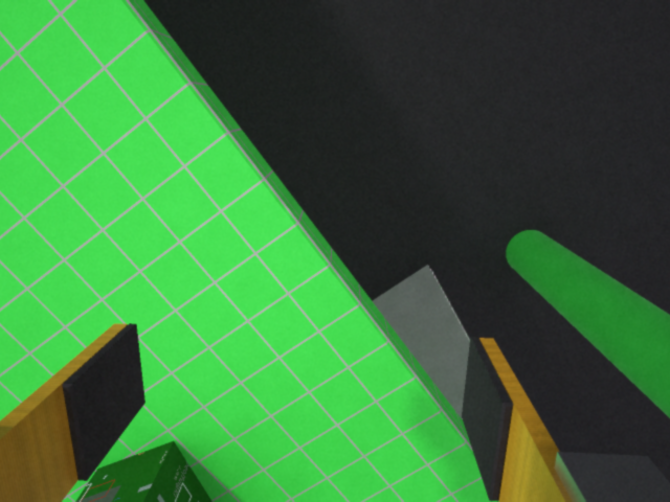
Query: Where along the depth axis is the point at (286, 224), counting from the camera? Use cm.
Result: ~22.5 cm.
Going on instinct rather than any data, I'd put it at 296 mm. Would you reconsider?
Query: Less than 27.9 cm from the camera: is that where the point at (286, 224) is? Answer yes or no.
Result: Yes.
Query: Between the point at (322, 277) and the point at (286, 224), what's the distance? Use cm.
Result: ~3.3 cm.
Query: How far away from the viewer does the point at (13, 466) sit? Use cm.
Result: ~7.8 cm.
